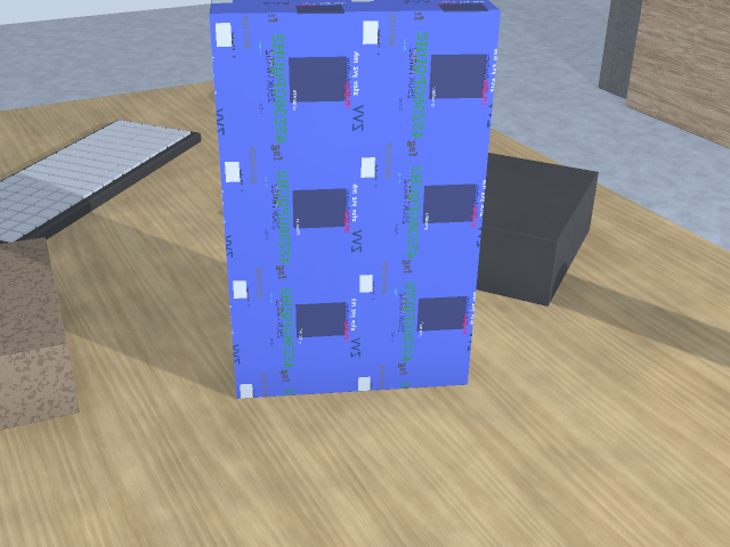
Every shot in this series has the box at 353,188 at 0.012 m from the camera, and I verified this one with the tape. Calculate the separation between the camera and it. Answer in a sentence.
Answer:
About 0.612 m, going by the photo. Is 0.012 m a typo?
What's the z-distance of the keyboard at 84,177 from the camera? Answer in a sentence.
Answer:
It's roughly 1.02 m from the lens.
